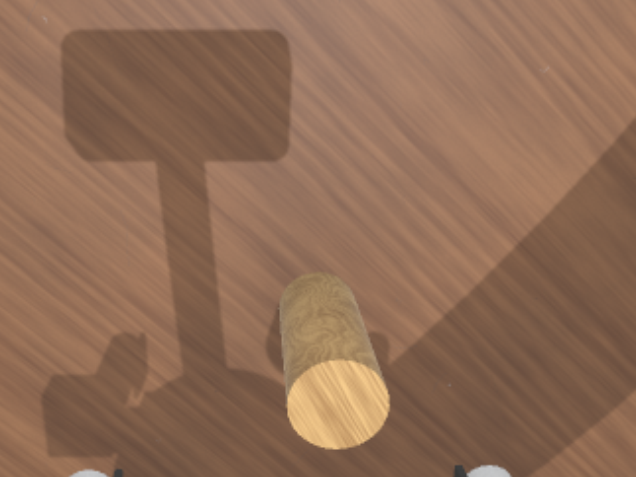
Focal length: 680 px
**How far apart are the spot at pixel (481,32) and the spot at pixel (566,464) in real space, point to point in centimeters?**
They're about 20.3 centimetres apart.

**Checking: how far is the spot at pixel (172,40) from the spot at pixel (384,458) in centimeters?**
approx 20.9 centimetres

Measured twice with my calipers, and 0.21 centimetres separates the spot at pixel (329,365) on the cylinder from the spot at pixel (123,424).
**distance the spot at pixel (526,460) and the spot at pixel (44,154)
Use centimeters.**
My estimate is 25.7 centimetres.

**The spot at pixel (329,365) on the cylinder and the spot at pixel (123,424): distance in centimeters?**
It looks closer to 13.7 centimetres, so I'd double-check that 0.21 centimetres.

